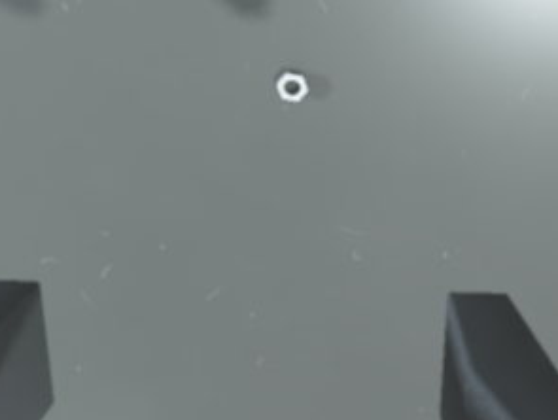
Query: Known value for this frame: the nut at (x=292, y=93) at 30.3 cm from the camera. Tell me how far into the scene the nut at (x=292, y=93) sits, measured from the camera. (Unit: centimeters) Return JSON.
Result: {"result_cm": 30.3}
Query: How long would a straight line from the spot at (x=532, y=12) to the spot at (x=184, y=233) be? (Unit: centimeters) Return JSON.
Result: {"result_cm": 20.7}
